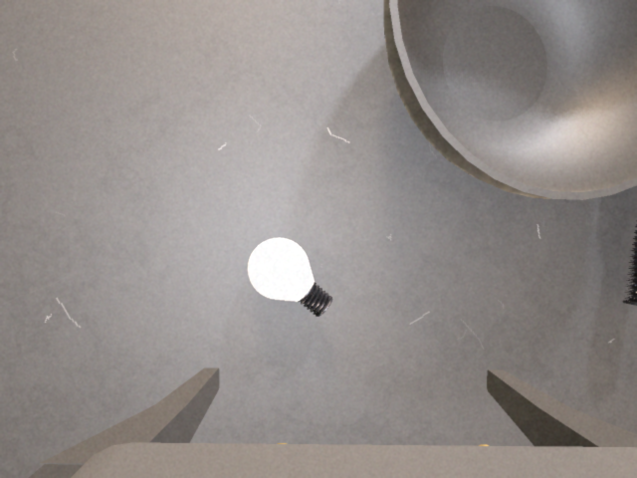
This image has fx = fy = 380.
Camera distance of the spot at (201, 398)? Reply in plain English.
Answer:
I'd estimate 4.4 in.
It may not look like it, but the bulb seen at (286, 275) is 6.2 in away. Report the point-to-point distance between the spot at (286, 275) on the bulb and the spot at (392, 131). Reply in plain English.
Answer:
It comes to 3.7 in.
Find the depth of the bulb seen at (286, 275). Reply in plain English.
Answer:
It's 6.2 in.
